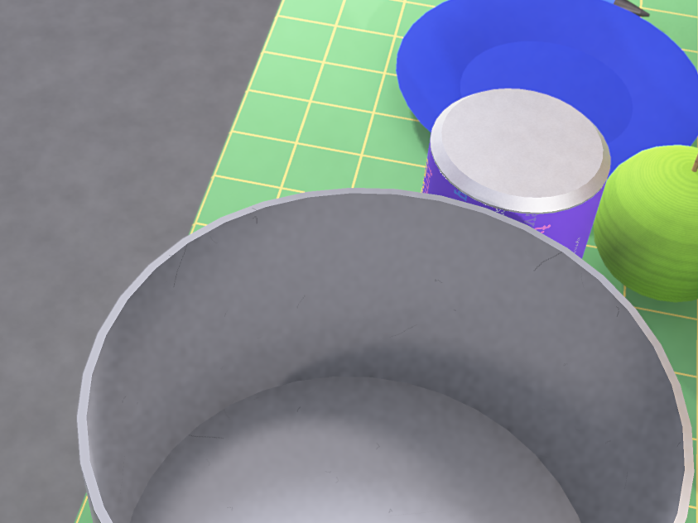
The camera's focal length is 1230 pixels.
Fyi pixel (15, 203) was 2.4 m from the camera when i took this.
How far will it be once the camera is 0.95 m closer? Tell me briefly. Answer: That would be 1.45 m.
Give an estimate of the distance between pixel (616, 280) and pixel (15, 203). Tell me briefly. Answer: It comes to 1.819 m.
